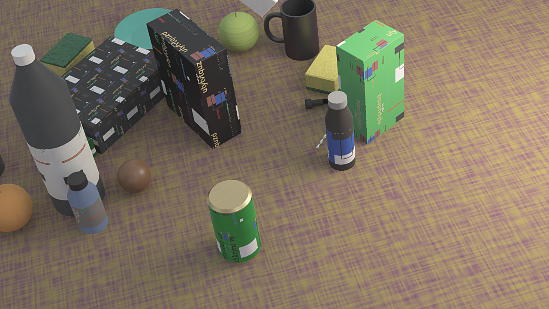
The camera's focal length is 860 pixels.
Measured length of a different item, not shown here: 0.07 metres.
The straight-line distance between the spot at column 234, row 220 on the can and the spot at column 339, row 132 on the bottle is 0.24 metres.
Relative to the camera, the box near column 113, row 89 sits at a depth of 1.54 metres.
